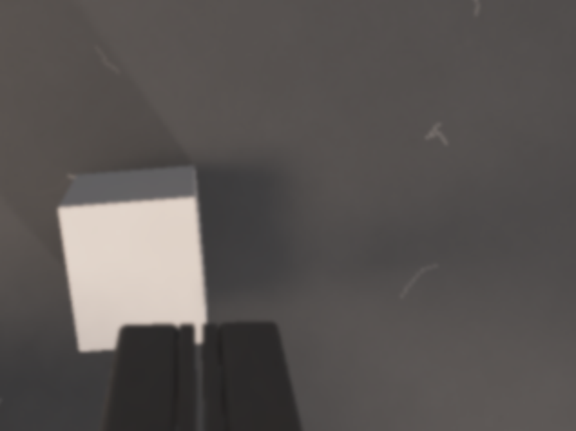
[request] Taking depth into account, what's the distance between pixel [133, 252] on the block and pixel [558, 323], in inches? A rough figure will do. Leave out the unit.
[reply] 4
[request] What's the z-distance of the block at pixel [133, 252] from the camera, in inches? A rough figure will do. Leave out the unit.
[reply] 4
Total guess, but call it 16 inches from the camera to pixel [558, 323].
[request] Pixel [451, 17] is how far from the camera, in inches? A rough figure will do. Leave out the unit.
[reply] 5
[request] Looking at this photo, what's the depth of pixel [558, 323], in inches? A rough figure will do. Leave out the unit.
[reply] 6
